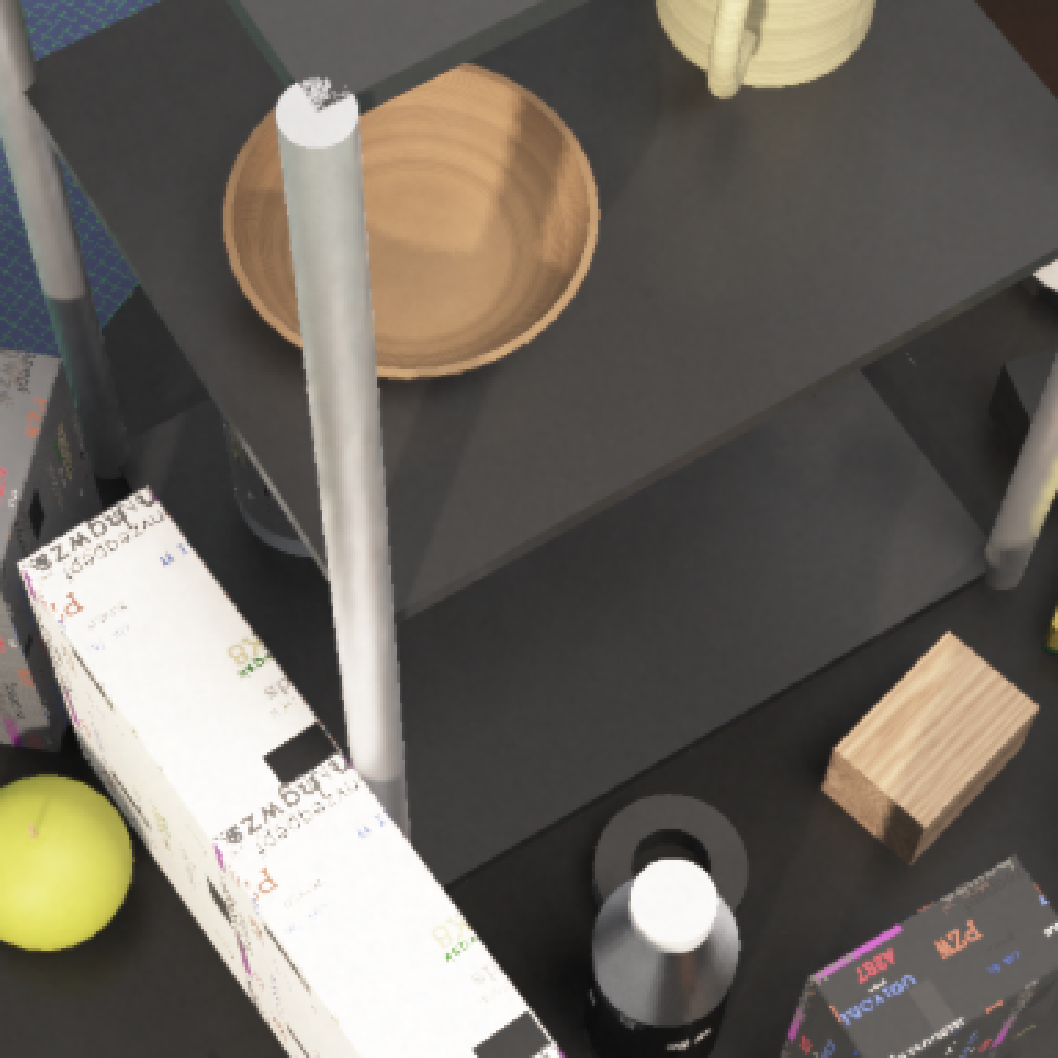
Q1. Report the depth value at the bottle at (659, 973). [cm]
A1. 101.2 centimetres.

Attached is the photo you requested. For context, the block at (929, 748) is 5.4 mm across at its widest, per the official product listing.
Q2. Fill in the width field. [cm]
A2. 5.4 mm can't be right. It looks like about 5.4 centimetres.

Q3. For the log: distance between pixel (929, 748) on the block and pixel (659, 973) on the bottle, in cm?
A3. 18.4 centimetres.

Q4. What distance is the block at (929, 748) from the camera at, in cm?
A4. 114 centimetres.

